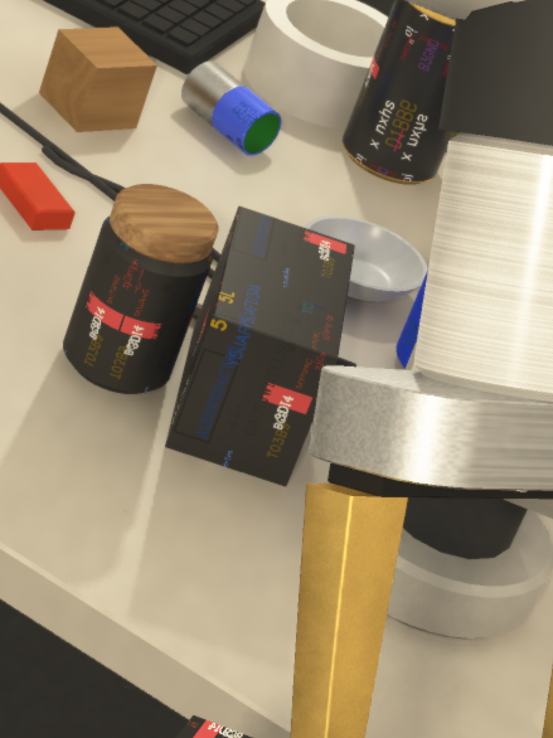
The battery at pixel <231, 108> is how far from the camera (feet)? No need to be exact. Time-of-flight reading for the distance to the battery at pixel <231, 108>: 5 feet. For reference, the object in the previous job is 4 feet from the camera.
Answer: 5 feet.
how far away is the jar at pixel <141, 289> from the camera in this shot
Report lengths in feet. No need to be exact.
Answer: About 4 feet.
